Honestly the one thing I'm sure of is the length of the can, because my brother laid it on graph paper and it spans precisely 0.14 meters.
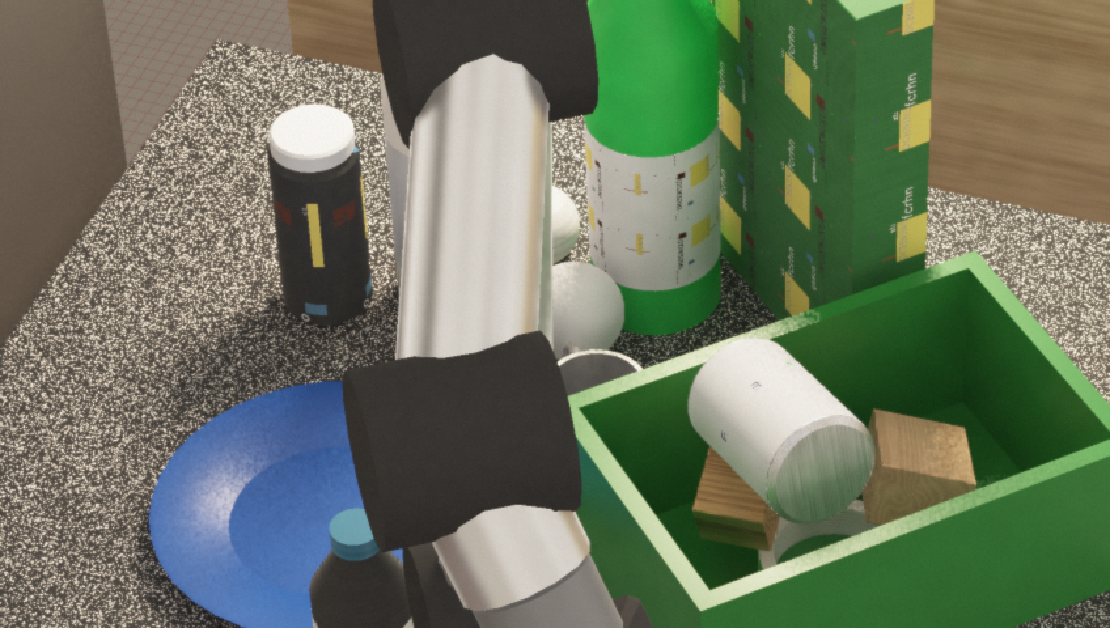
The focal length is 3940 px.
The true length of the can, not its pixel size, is 0.14 meters.
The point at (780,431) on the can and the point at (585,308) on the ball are 0.31 meters apart.
